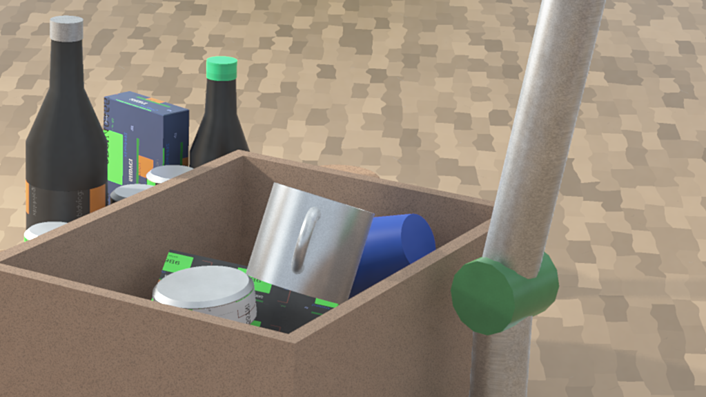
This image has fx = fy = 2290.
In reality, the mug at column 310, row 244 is 0.09 m wide.
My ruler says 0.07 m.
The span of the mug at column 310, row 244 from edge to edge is 0.07 m.
